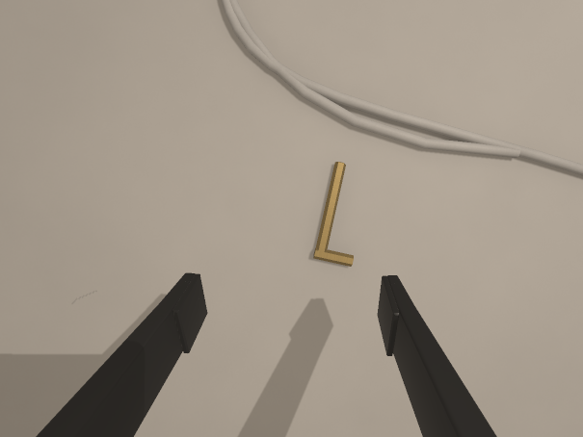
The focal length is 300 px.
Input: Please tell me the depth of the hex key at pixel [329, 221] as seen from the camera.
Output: 152mm
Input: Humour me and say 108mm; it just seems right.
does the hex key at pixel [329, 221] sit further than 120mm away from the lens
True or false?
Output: true
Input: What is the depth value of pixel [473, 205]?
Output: 156mm
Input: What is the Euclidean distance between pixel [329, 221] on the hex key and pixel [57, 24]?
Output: 168mm
